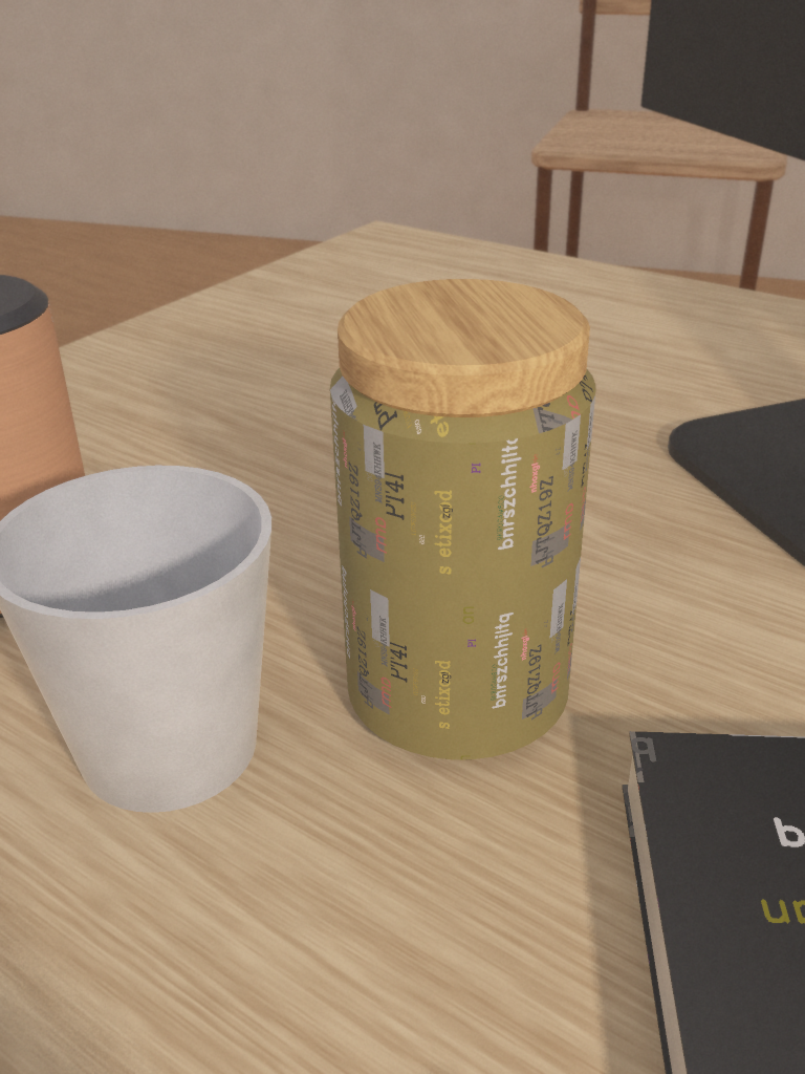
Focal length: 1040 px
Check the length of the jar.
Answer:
around 15 centimetres
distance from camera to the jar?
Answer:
around 29 centimetres
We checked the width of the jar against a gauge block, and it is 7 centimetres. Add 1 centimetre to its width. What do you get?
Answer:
8 centimetres
